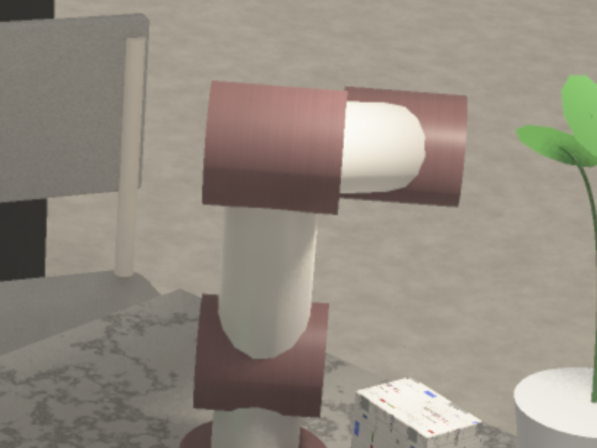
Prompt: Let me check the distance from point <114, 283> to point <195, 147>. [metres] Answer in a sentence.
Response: I'd say 1.83m.

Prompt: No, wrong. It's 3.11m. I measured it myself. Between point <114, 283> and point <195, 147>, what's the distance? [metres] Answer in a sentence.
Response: It's 3.11m, as stated.

